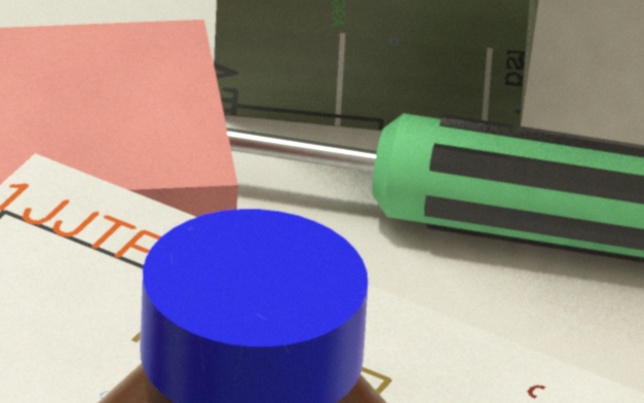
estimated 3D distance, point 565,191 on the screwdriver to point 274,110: 6.4 cm
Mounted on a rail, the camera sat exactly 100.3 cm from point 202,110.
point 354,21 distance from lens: 106.7 cm
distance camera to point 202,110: 100.3 cm
